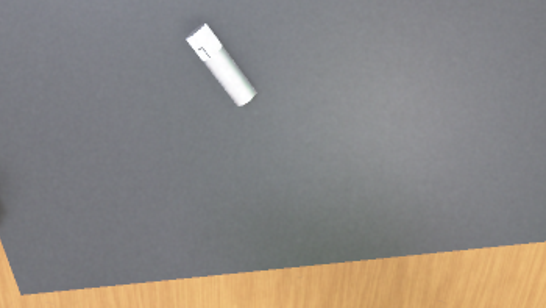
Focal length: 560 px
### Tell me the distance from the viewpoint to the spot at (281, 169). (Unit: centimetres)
37.2 centimeters

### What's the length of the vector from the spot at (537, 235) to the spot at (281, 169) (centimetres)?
18.8 centimeters

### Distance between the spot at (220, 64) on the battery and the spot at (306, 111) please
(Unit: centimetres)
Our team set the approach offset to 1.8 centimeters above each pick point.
6.5 centimeters

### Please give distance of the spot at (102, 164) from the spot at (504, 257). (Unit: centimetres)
29 centimeters

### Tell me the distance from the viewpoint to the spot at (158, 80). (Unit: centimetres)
34 centimeters

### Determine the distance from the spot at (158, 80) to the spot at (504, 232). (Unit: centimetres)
25.9 centimeters

